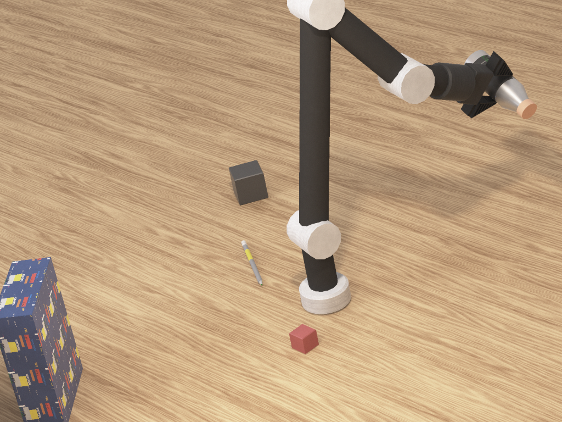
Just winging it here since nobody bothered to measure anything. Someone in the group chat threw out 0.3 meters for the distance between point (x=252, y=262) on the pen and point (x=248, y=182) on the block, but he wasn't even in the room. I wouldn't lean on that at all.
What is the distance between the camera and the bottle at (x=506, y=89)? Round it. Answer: 2.6 meters.
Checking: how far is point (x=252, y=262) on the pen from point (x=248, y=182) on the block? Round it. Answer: 0.2 meters.
